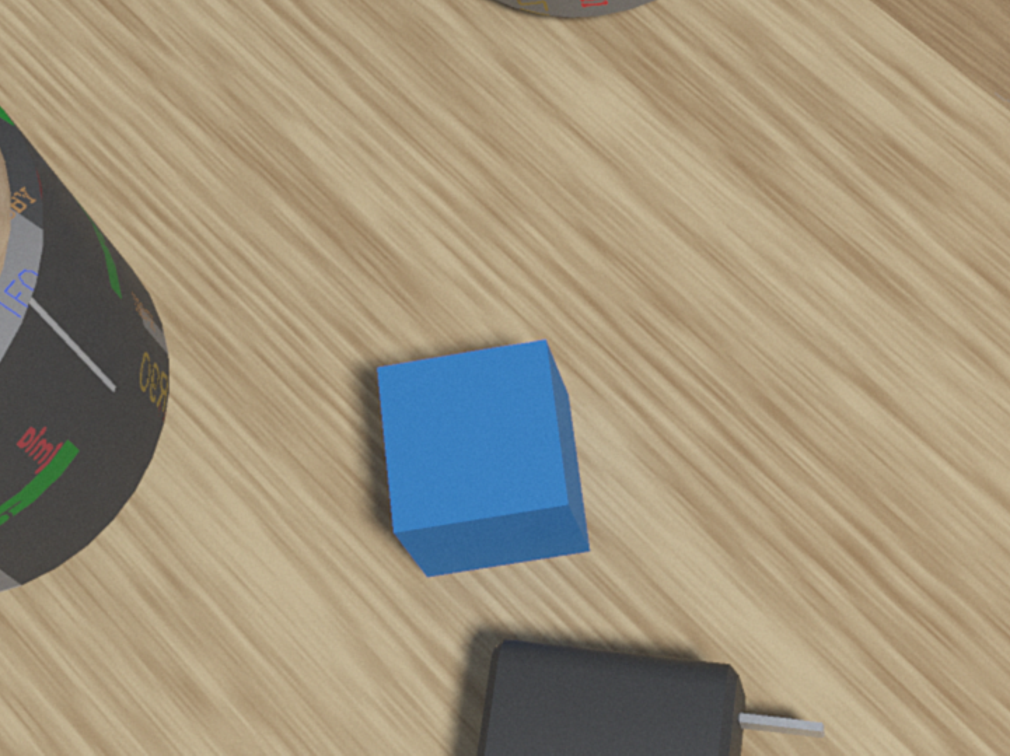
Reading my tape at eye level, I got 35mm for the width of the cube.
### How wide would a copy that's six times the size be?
Going by the figure you gave, it's 210mm.

